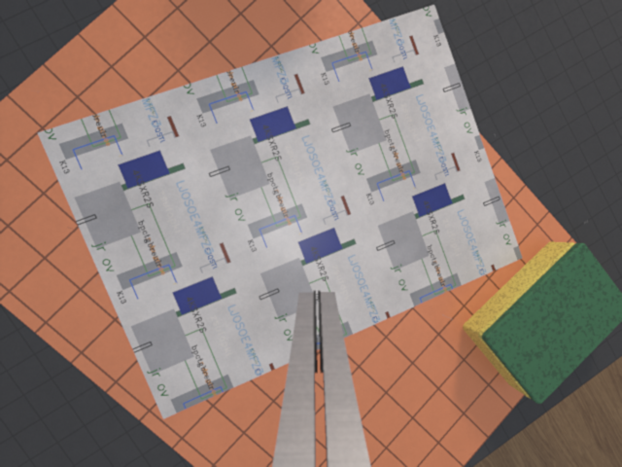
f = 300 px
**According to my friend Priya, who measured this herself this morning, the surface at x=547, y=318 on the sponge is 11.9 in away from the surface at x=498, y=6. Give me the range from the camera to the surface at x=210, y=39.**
About 10.2 in

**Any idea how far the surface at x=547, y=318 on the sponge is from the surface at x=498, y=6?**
11.9 in

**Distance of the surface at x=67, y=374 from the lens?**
About 9.8 in

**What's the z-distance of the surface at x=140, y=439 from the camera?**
About 10.1 in

